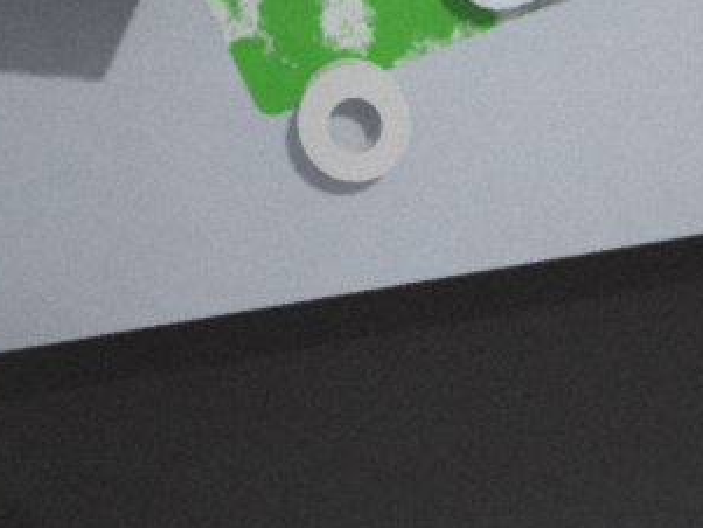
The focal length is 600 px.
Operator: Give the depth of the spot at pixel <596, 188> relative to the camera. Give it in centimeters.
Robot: Looks like 42.2 cm.
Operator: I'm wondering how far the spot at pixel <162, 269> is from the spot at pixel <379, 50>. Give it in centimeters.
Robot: approx 20.2 cm
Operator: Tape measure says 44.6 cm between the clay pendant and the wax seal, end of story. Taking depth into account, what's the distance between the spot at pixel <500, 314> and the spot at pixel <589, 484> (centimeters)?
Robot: Just about 30.3 cm.
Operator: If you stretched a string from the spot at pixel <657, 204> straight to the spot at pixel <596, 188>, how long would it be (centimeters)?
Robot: Roughly 5.1 cm.
